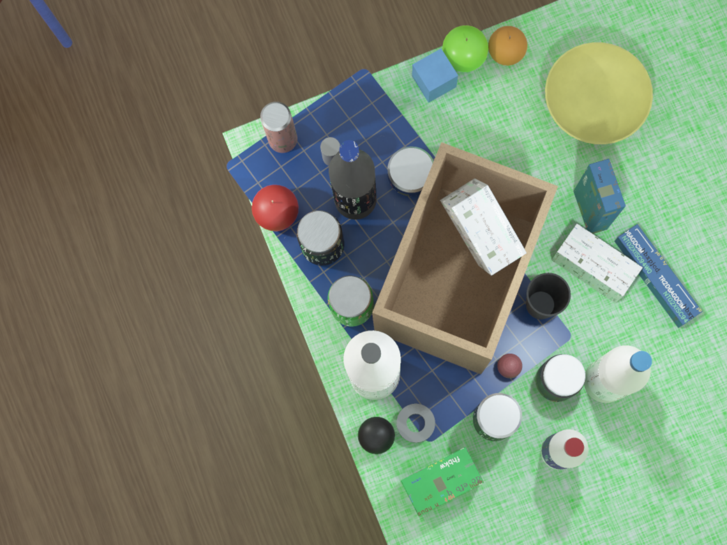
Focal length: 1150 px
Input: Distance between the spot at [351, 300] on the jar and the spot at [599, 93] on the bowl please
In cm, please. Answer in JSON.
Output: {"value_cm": 61}
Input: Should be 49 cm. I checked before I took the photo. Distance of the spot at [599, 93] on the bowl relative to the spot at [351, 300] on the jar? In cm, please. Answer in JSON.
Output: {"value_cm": 49}
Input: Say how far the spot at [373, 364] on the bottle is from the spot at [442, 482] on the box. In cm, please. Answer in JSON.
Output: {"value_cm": 24}
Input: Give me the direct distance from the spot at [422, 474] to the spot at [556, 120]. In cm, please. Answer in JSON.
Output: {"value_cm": 54}
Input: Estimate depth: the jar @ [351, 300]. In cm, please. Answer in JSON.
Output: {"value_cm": 156}
